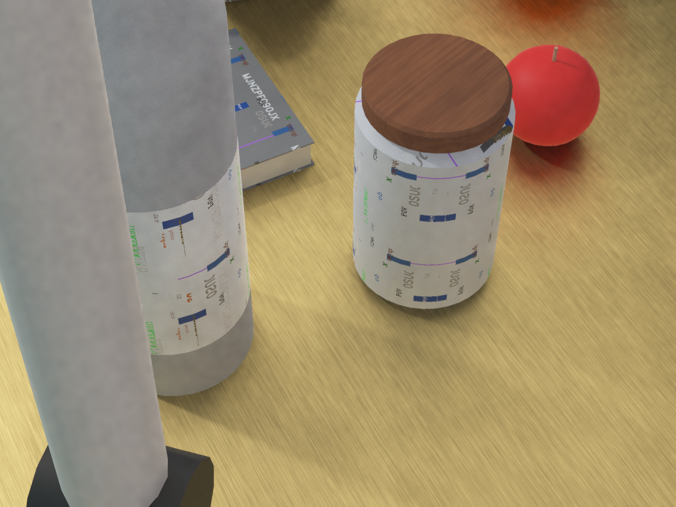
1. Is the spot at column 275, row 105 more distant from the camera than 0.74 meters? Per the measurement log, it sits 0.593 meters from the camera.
no
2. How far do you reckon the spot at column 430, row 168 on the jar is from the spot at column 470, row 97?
The distance from the spot at column 430, row 168 on the jar to the spot at column 470, row 97 is 0.03 meters.
